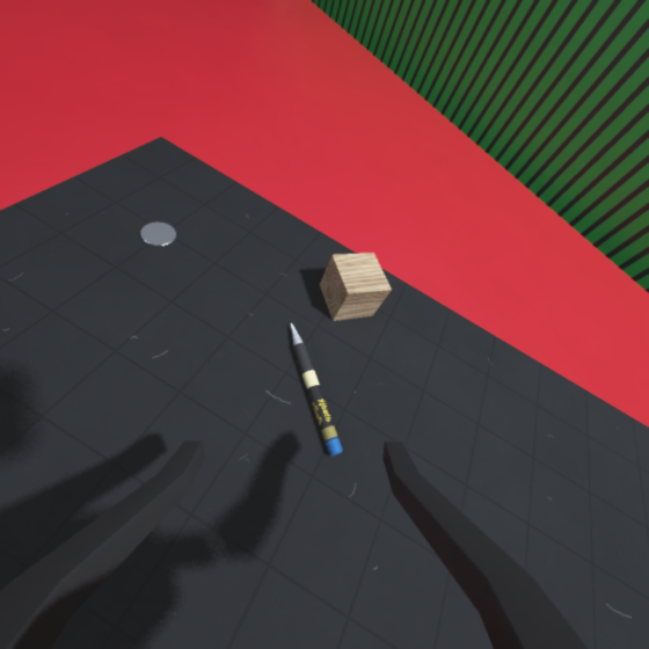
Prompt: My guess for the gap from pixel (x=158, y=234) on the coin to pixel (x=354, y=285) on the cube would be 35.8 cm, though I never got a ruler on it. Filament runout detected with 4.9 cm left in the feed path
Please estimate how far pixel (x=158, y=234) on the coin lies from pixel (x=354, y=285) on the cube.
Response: Roughly 15.4 cm.

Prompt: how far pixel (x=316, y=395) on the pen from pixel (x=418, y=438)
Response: My estimate is 7.7 cm.

